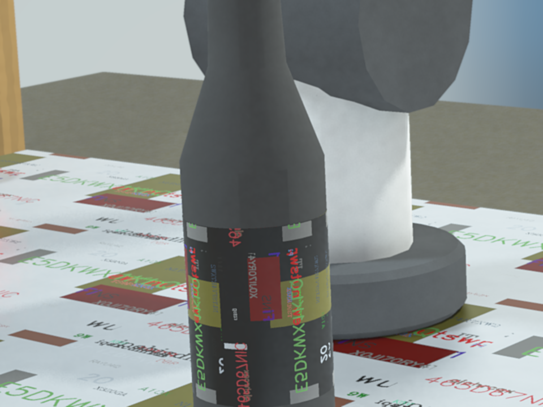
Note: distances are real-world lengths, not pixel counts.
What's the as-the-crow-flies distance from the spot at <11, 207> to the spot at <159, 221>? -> ~130 mm.
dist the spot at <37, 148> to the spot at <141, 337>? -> ~5071 mm.
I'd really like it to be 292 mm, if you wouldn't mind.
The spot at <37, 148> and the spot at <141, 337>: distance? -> ~5071 mm.
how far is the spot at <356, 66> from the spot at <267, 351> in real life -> ~246 mm.
